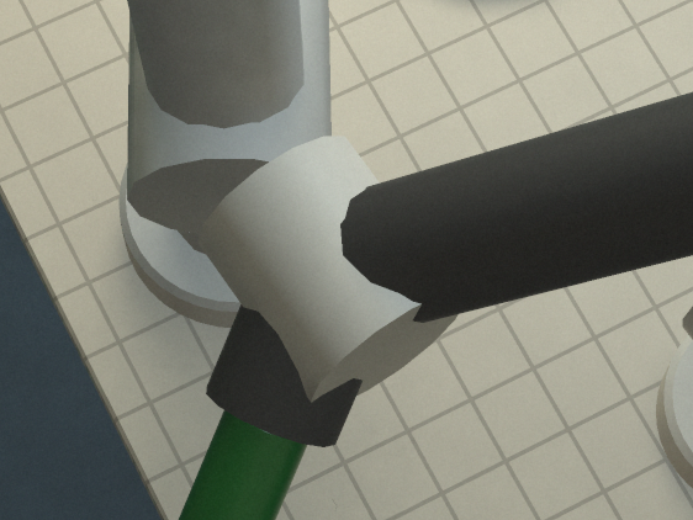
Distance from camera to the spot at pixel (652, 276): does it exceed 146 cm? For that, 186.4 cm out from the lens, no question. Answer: Yes
